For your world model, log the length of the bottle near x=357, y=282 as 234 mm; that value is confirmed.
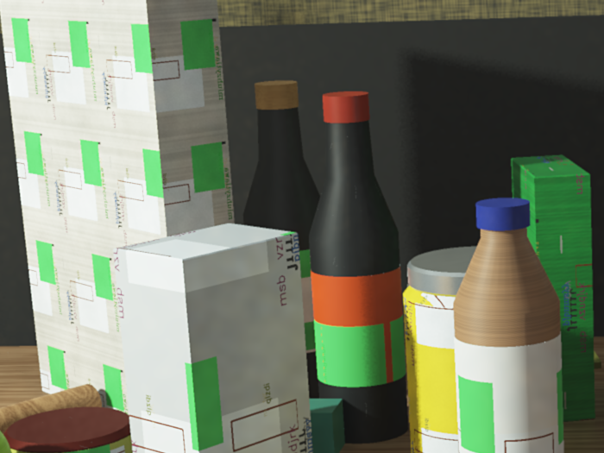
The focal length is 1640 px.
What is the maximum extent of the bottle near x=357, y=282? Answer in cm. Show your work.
Actual size: about 23.4 cm (your figure)
So the length is 23.4 cm.
